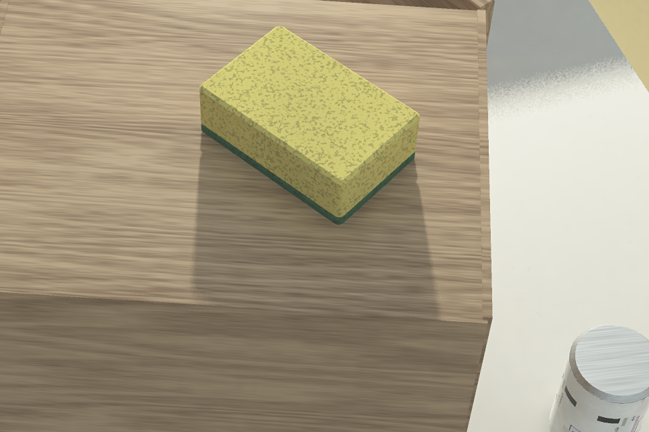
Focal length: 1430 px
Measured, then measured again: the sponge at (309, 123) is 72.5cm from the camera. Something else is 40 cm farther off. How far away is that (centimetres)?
112.5 cm
